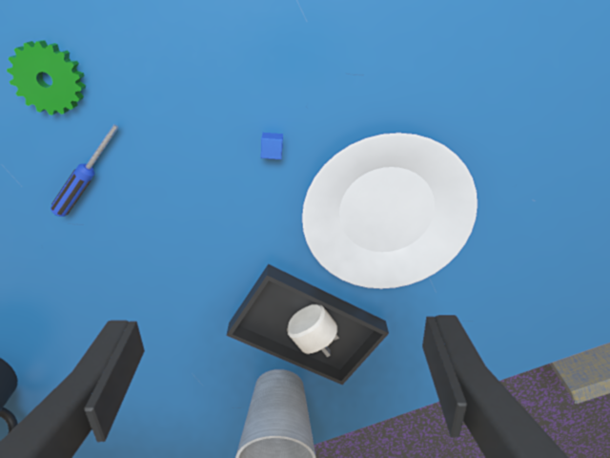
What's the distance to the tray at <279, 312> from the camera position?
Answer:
About 48.5 centimeters.
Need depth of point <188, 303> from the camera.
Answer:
About 48.2 centimeters.
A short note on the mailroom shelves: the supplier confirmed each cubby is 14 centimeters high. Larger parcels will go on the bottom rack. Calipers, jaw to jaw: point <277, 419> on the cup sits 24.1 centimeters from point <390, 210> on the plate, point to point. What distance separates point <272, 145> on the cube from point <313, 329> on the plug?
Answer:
About 18.7 centimeters.
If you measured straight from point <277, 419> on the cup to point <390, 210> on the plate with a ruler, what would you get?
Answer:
24.1 centimeters.
